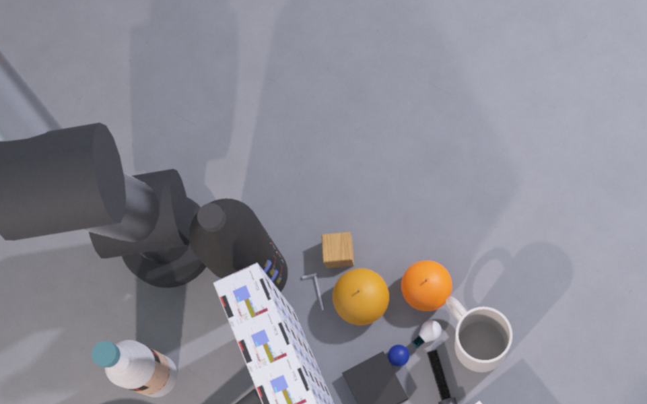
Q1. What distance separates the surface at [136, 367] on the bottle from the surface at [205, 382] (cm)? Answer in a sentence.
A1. The segment joining the surface at [136, 367] on the bottle and the surface at [205, 382] has a length of 17 centimetres.

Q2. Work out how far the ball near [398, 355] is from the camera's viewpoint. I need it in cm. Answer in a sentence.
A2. The scene depth at the ball near [398, 355] is 134.9 centimetres.

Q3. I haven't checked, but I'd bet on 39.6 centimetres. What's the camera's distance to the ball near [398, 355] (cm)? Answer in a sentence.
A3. Measured from the camera, the ball near [398, 355] is 134.9 centimetres away.

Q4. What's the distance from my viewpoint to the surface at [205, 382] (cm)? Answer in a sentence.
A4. Measured from the camera, the surface at [205, 382] is 139.8 centimetres away.

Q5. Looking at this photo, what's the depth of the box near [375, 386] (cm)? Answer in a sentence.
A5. The distance between the lens and the box near [375, 386] is 134.8 centimetres.

